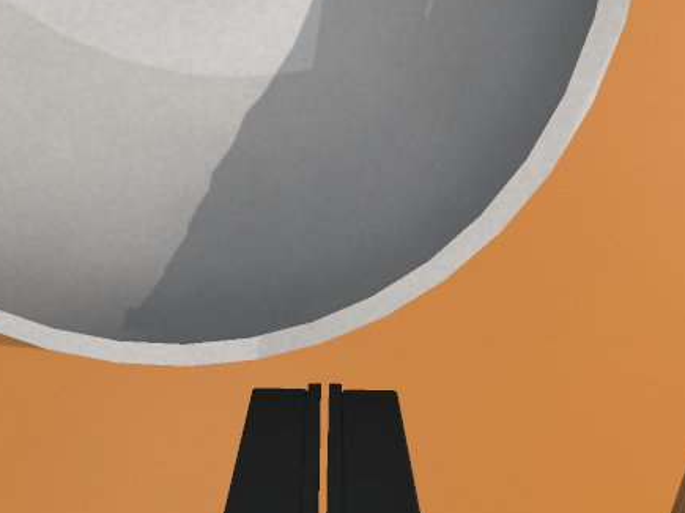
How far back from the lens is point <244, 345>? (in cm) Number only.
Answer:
9.1
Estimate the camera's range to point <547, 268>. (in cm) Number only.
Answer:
12
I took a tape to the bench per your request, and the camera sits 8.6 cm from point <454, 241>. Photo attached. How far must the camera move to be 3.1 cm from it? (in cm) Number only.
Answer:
5.5
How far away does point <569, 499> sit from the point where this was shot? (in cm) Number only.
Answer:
14.2
